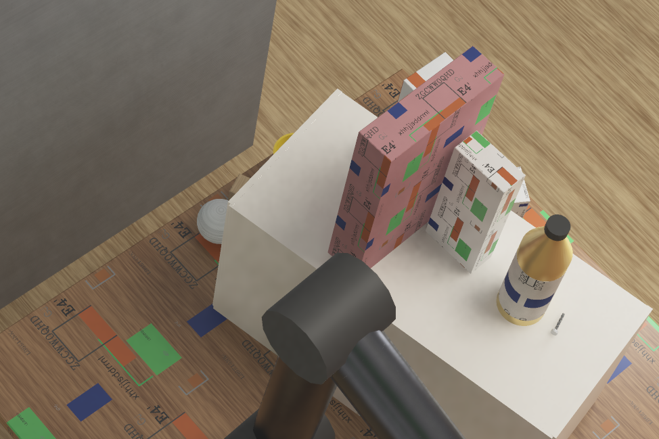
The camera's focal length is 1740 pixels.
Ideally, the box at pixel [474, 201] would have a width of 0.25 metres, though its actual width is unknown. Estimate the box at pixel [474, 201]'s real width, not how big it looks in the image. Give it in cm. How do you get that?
Depth ≈ 219.5 cm
Edge pixels: (441, 188), (507, 216)
Size in pixels = √((507 - 441)² + (216 - 188)²) = 72 px
Real size = depth · size in pixels / focal length = 219.5 · 72 / 1740 = 9.1 cm
